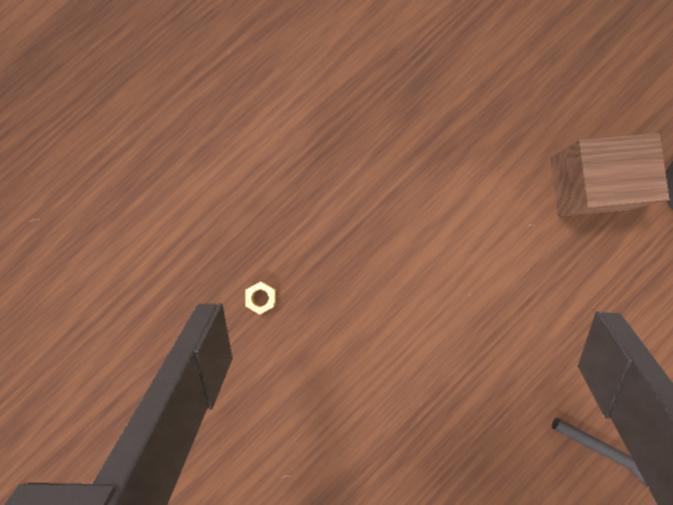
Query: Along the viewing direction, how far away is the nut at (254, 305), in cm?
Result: 21.4
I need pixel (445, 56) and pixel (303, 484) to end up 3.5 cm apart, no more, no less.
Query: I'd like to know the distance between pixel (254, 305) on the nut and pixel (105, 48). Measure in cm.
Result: 14.6
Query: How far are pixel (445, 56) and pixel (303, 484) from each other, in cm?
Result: 22.1
